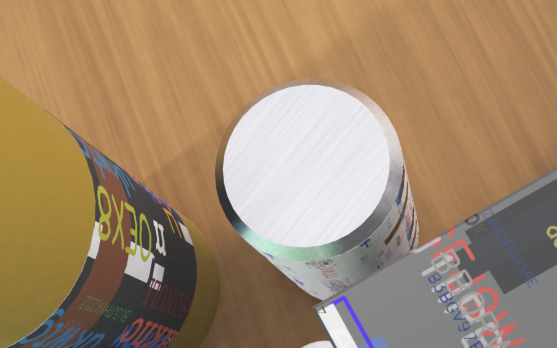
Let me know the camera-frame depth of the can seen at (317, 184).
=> ~31.3 cm
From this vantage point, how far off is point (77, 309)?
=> ~29.6 cm
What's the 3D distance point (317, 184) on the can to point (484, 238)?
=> ~11.5 cm
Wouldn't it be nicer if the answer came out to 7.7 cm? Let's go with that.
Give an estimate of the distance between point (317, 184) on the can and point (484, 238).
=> ~11.5 cm
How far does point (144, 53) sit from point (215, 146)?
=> ~6.6 cm
